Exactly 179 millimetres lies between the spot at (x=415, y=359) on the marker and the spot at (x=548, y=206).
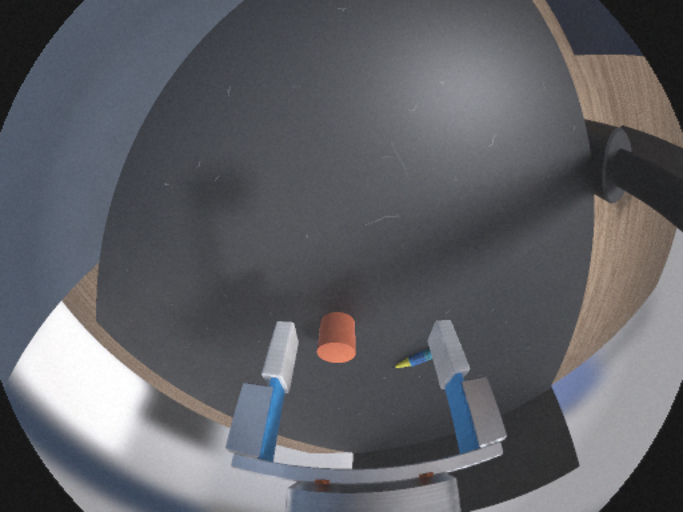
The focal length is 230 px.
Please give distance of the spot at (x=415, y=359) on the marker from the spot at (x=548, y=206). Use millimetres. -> 179
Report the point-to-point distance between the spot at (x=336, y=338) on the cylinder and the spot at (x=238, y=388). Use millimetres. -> 248
